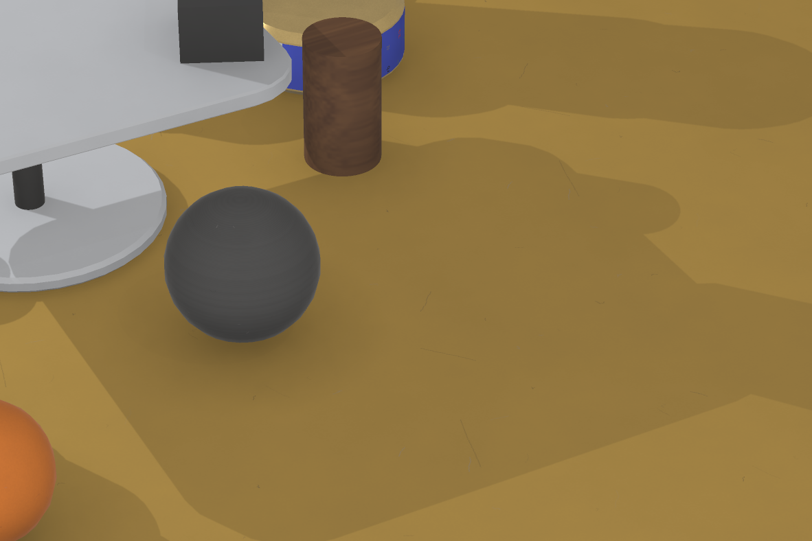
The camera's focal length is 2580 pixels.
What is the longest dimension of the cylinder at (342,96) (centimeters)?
Approximately 7.5 centimetres.
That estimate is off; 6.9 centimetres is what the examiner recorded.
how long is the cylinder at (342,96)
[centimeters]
6.9 centimetres.
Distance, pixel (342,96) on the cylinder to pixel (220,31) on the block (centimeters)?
Approximately 9.2 centimetres.
